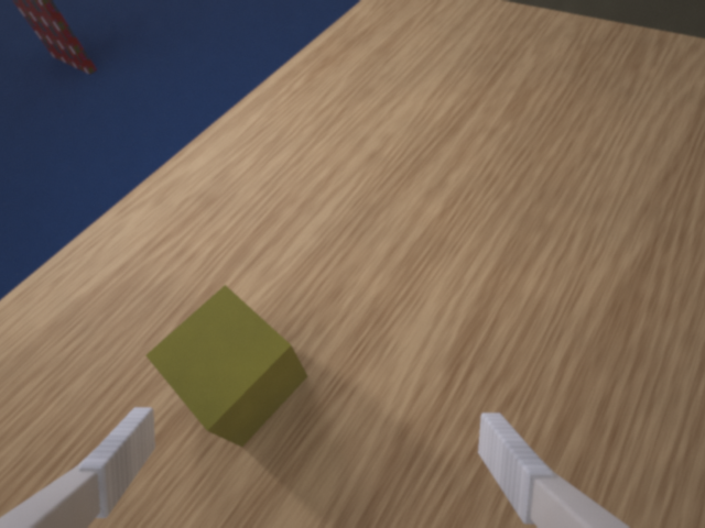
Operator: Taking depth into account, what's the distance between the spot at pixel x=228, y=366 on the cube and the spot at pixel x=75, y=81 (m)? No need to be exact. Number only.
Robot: 2.4
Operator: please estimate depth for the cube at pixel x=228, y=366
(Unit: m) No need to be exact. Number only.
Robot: 0.16
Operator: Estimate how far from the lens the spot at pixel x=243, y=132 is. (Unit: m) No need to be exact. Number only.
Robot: 0.31
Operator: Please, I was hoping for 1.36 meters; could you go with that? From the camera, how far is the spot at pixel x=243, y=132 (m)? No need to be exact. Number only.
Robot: 0.31
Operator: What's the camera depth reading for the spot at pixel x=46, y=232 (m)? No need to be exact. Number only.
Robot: 1.36
